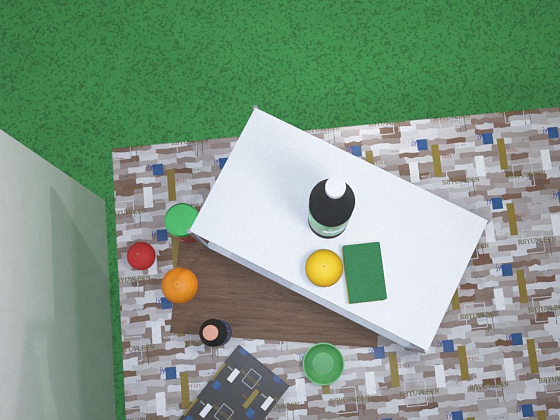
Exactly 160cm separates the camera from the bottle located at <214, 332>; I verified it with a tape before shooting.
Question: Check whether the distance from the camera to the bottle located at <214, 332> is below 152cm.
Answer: no

